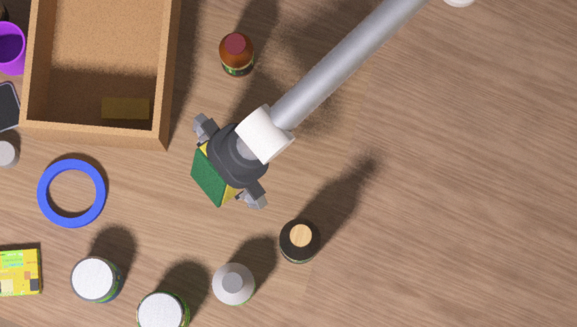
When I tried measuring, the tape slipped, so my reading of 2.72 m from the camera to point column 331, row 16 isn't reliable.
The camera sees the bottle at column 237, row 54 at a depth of 2.32 m.
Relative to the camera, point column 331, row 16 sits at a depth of 2.47 m.
